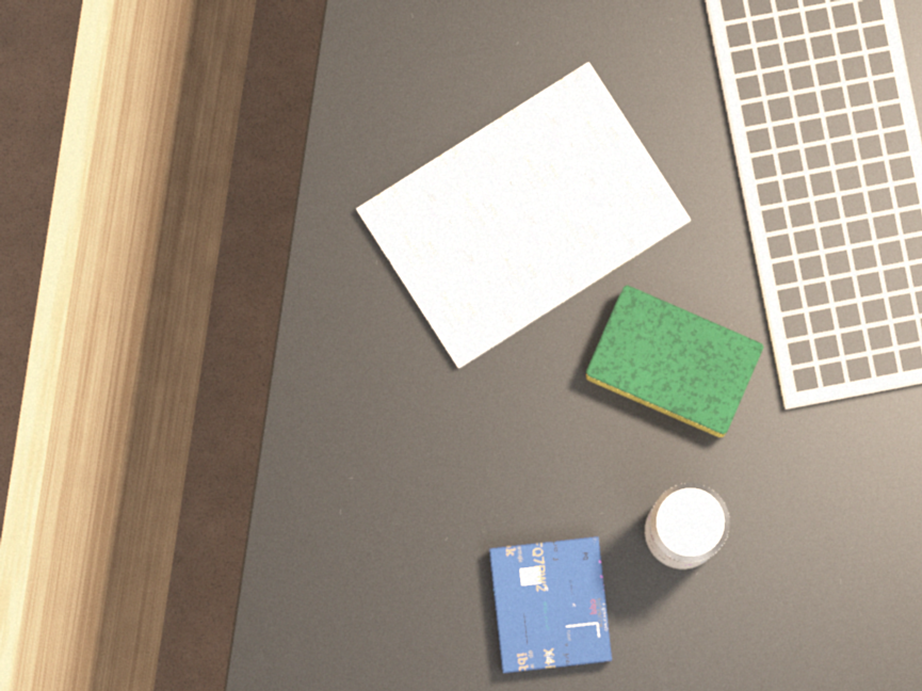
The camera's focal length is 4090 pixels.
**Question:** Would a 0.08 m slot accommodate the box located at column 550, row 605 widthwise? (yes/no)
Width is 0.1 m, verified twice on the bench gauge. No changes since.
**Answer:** no

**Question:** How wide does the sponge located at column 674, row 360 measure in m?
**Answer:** roughly 0.09 m

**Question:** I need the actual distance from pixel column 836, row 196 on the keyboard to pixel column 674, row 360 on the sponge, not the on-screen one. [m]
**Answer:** roughly 0.22 m

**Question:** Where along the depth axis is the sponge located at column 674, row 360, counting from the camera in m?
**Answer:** roughly 3.81 m

